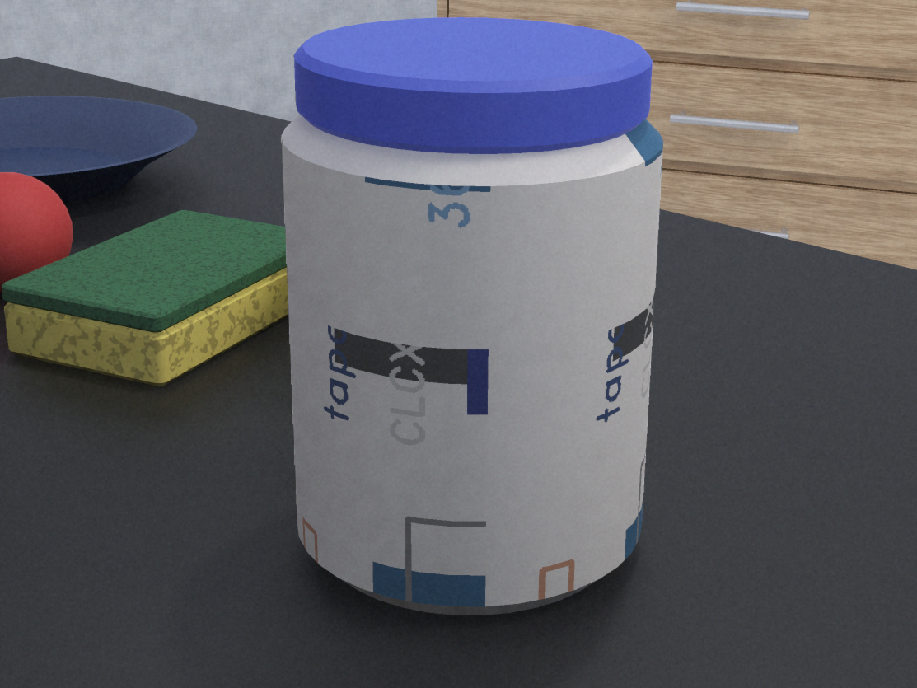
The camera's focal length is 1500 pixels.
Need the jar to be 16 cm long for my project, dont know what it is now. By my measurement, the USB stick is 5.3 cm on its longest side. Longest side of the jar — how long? Roughly 14 cm.
